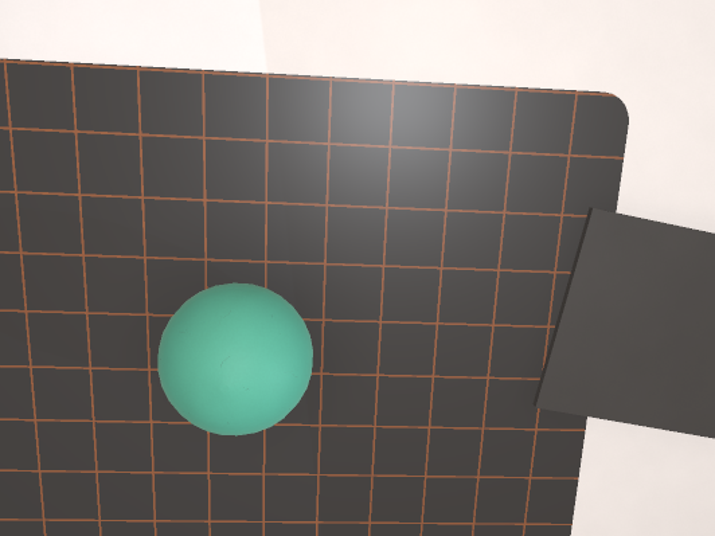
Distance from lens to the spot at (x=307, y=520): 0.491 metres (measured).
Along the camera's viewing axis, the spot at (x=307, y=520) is 0.491 metres out.
